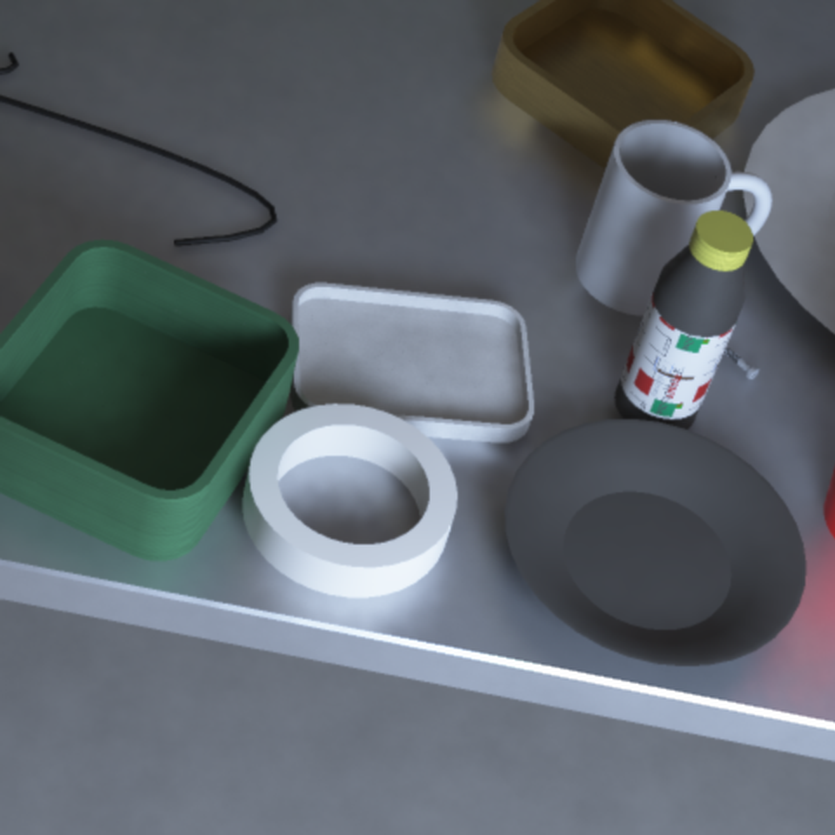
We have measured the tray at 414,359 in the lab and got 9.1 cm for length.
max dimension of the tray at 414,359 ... 9.1 cm
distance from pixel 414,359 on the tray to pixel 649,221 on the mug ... 10.8 cm
